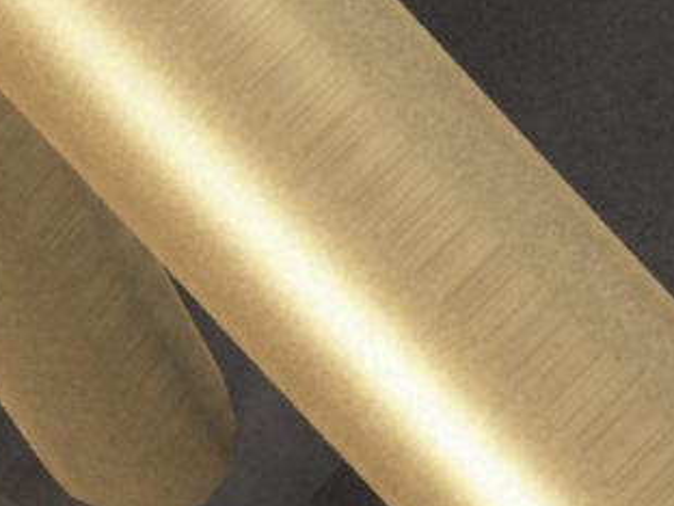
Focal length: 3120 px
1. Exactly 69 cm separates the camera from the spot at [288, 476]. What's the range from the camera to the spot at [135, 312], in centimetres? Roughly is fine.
62 cm
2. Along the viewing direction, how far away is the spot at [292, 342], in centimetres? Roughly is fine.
37 cm
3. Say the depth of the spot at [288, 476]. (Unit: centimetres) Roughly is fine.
69 cm
